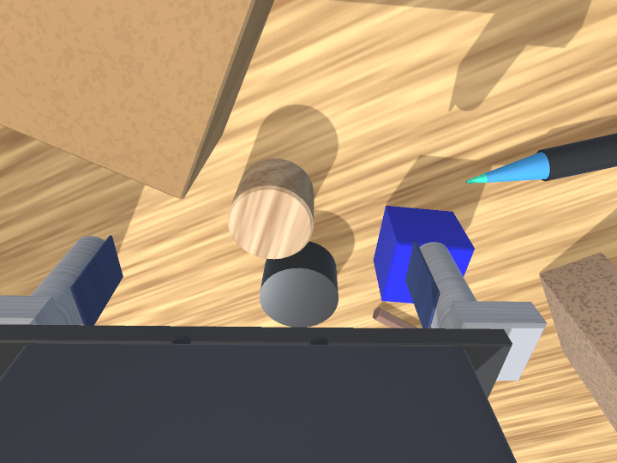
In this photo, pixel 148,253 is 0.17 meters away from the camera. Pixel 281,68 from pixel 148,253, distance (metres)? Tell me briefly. It comes to 0.097 meters.
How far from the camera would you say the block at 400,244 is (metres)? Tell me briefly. The depth is 0.133 meters.
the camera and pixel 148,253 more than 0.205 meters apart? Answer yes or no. no
